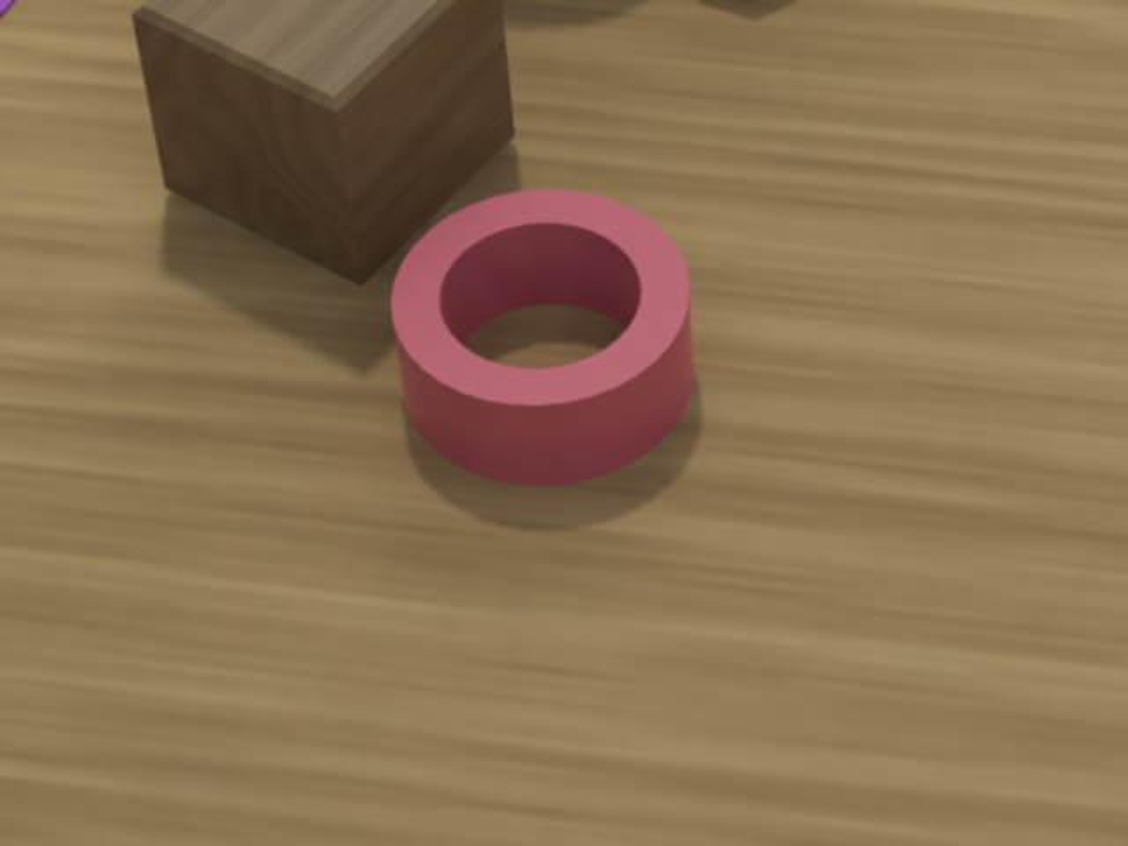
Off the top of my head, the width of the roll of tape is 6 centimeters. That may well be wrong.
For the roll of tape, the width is 5 centimeters.
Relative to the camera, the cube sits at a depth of 62 centimeters.
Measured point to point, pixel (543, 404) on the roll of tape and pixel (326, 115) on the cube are 6 centimeters apart.
